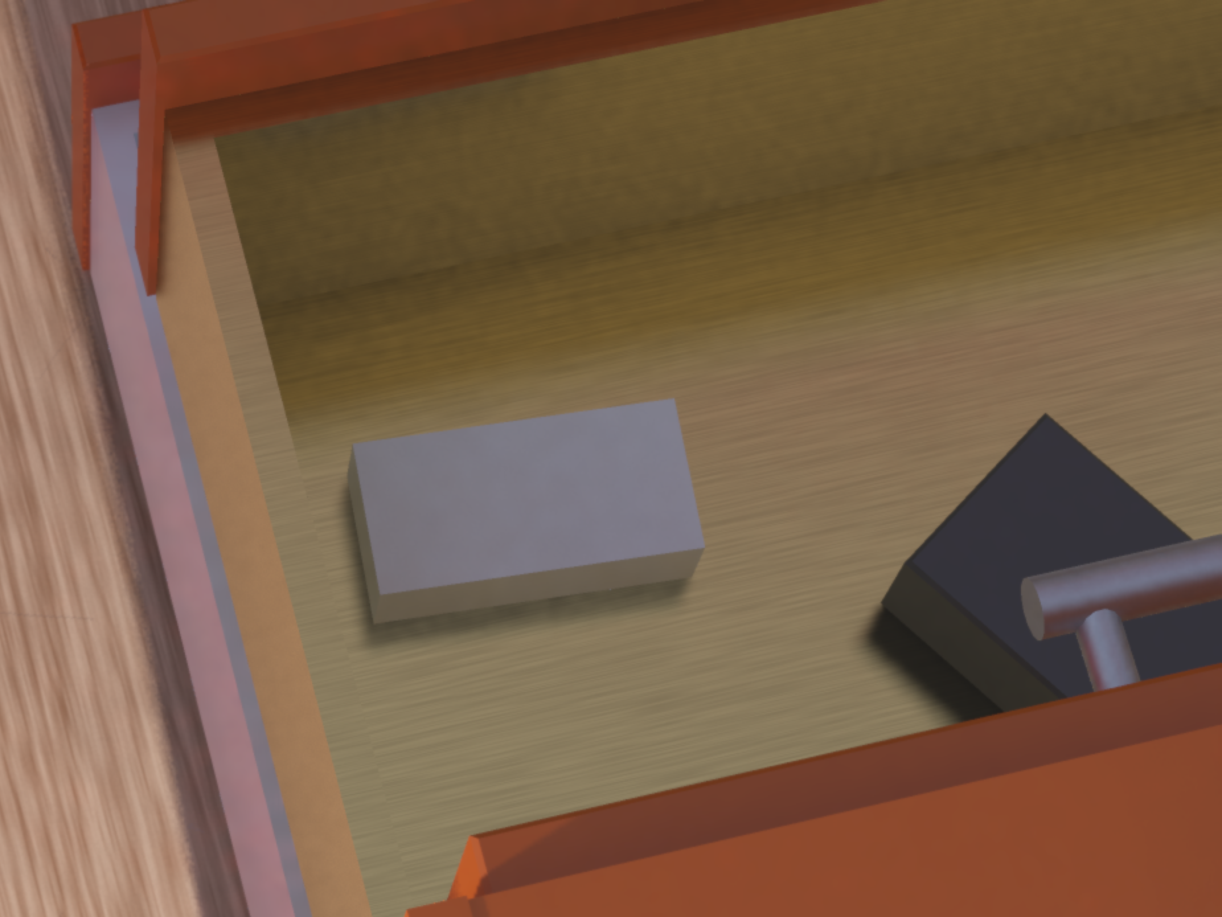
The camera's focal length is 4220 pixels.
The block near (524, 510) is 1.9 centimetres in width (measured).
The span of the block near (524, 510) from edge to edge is 1.9 centimetres.
